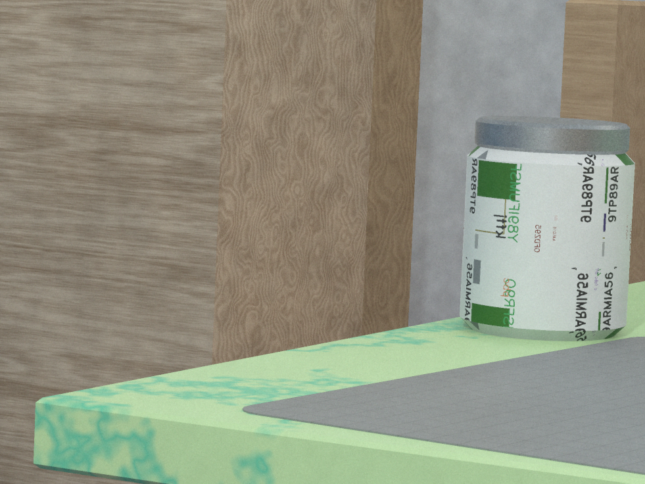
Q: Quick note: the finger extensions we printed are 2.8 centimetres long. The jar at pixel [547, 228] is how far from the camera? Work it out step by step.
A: True span: about 8.5 cm
Edge pixels: (464, 224), (630, 232)
Span in pixels = sqrt((630 - 464)^2 + (232 - 224)^2) = 166 px
Focal length: about 2640 px
Depth = focal length * true span / span in pixels = 2640 * 8.5 / 166 = 135.2 cm
